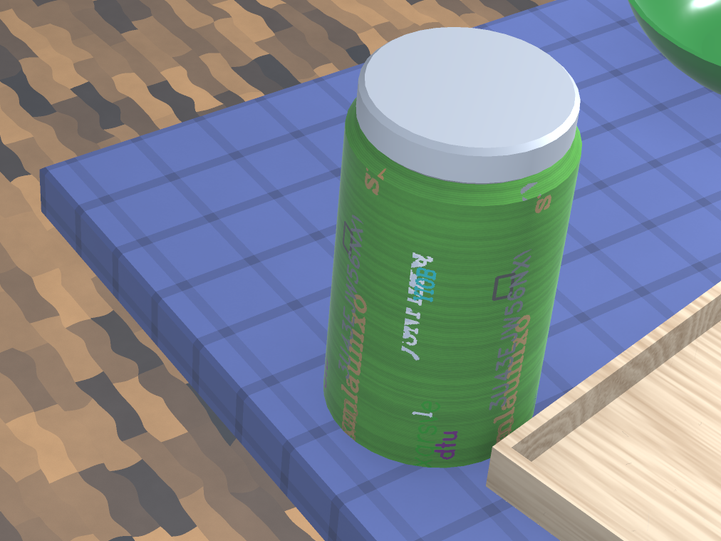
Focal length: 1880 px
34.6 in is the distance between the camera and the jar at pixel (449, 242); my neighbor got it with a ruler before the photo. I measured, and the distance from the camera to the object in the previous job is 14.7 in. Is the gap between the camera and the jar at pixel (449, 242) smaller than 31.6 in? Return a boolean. false
